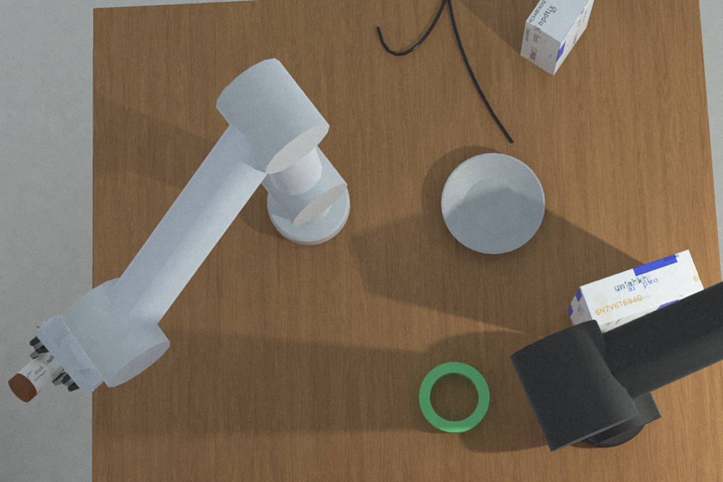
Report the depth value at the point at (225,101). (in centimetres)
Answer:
About 193 centimetres.
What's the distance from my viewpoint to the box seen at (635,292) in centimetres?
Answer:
About 219 centimetres.
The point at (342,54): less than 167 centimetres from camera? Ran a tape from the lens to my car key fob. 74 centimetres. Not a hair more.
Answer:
No.
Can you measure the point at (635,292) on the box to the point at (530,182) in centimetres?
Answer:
About 32 centimetres.
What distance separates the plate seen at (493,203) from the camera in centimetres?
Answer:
About 245 centimetres.
